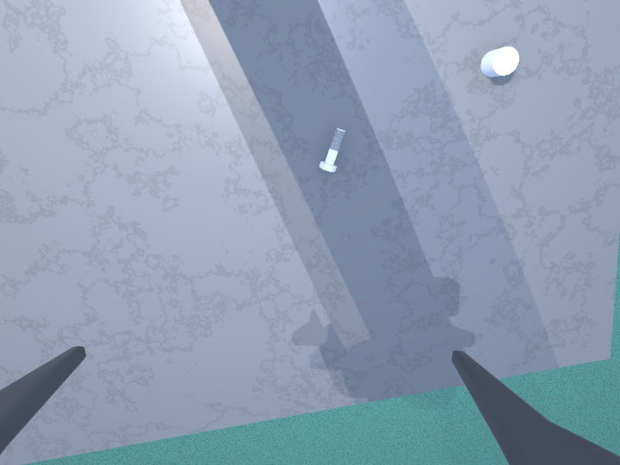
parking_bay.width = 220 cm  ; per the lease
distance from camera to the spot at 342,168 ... 39.1 cm
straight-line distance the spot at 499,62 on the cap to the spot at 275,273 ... 31.9 cm
